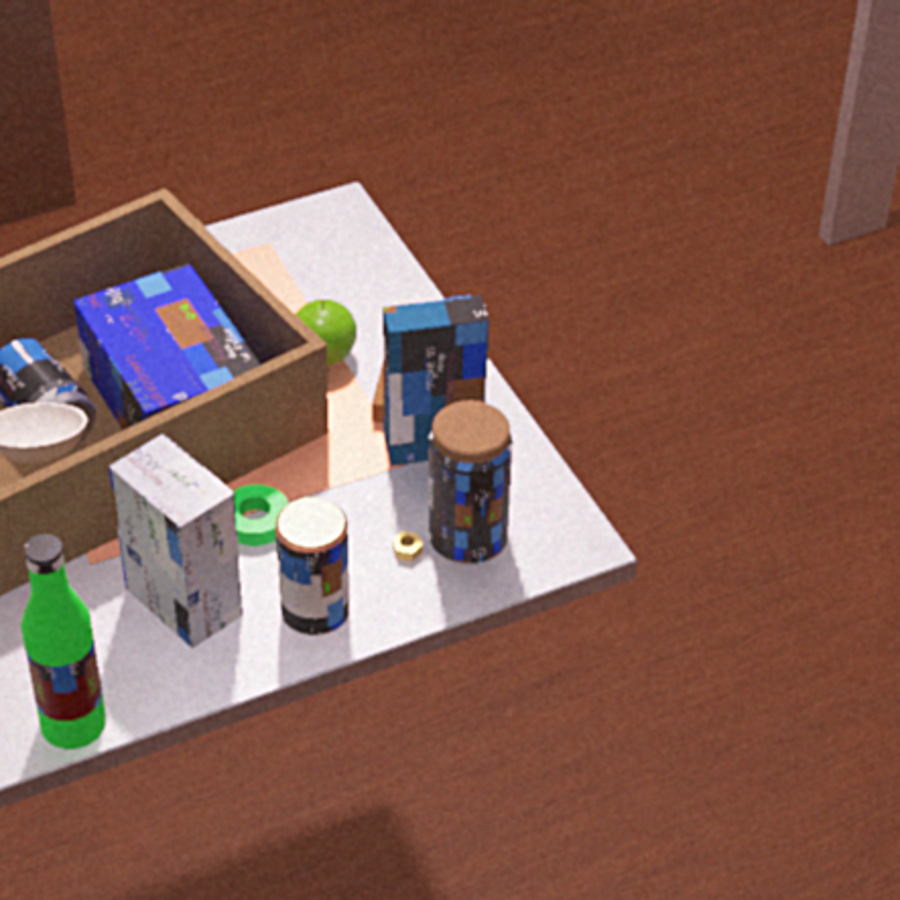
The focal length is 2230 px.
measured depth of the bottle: 1.87m
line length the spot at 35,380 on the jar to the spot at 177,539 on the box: 0.33m
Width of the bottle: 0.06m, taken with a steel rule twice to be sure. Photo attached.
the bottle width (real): 0.06m
